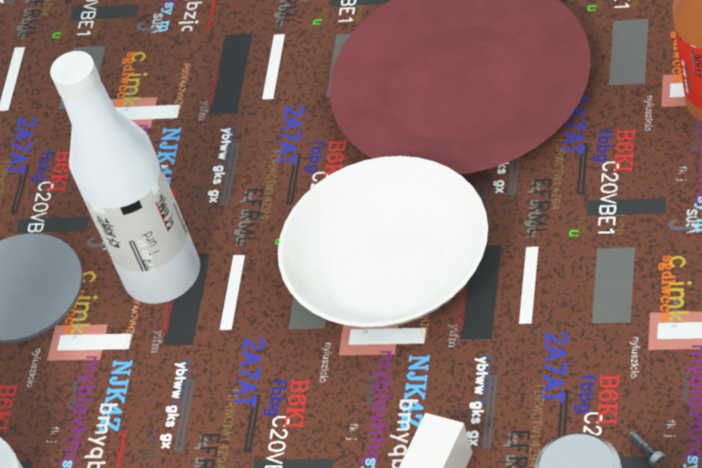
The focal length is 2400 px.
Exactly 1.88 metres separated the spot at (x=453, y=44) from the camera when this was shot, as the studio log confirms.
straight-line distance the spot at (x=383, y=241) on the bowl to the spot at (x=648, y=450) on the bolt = 0.28 metres.
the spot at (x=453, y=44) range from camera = 1.88 metres.
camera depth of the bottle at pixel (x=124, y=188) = 1.68 metres.
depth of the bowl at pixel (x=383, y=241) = 1.77 metres.
